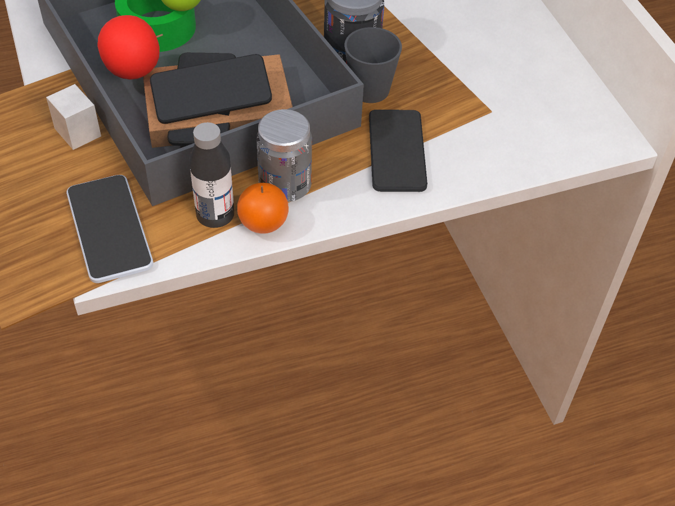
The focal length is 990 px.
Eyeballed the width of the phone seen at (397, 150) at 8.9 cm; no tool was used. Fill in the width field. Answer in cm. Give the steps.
Distance: about 129.0 cm
Opposite edges: (370, 152), (424, 149)
Span in the image = sqrt((424 - 370)^2 + (152 - 149)^2) = 54 px
True span = distance * span in the image / focal length = 129.0 * 54 / 990 = 7.0 cm
